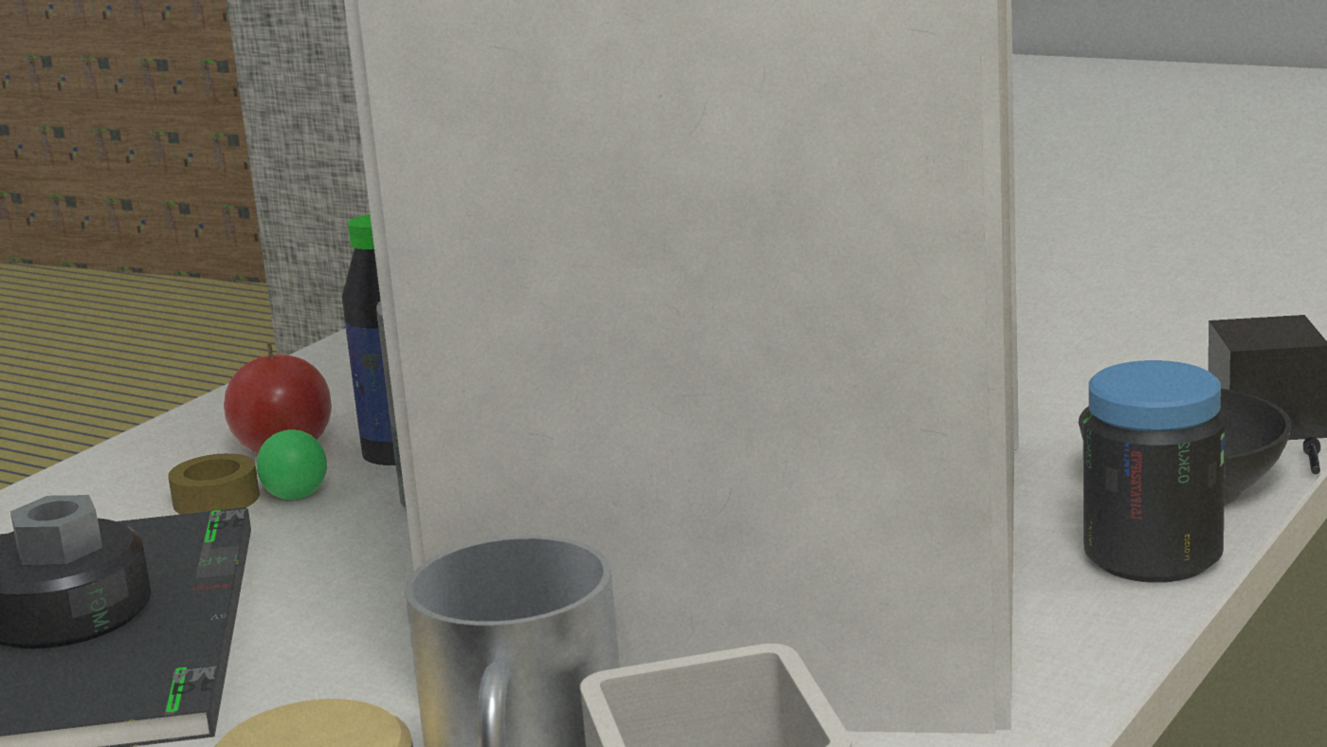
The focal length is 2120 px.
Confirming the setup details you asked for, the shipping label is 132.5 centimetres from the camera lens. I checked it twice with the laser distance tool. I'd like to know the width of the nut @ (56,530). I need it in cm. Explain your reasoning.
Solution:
Distance from the camera ≈ 102.8 cm
Opposite edges: (15, 537), (98, 522)
Size in the image = √((98 - 15)² + (537 - 522)²) = 84 px
Real size = distance from the camera · size in the image / focal length = 102.8 · 84 / 2120 = 4.1 cm
